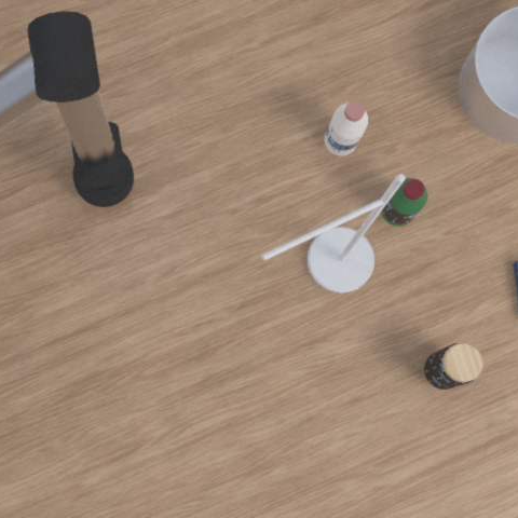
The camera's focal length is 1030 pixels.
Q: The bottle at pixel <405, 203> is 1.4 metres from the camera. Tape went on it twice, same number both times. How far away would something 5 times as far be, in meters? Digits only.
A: 7
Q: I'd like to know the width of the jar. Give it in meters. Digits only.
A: 0.05
